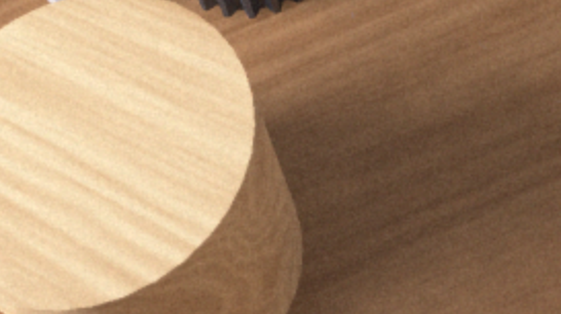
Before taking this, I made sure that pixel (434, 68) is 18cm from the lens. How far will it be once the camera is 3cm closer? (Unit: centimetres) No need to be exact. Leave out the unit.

15

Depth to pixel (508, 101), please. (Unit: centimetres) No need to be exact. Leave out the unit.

17

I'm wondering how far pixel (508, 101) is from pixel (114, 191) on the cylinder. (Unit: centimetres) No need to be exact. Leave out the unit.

8

